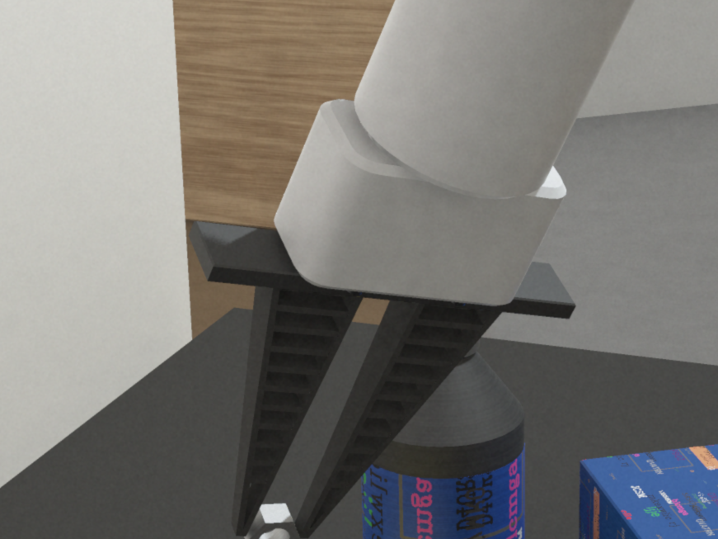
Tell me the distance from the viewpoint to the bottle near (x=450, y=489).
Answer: about 0.75m
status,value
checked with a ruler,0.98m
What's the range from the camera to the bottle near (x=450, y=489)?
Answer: 0.98m
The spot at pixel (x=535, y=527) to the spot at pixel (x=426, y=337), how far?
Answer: about 0.42m
